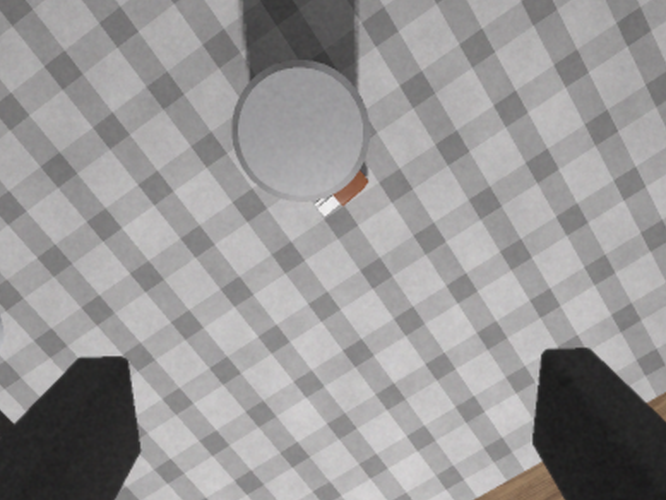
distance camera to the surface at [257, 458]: 47 centimetres.
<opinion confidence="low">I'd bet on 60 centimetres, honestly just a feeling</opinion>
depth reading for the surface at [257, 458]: 47 centimetres.
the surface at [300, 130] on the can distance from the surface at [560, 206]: 23 centimetres.
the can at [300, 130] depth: 29 centimetres.
